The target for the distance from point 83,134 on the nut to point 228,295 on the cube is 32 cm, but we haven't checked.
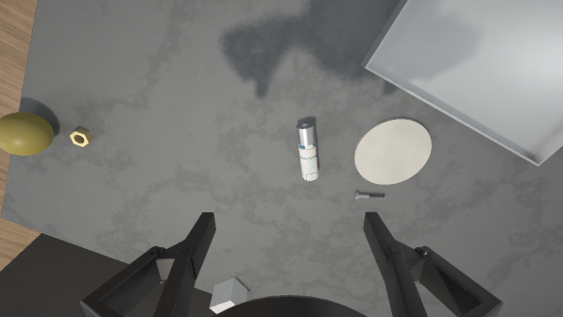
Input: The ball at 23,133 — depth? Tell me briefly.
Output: The depth is 24.3 cm.
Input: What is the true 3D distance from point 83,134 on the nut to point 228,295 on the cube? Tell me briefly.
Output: It comes to 28.6 cm.
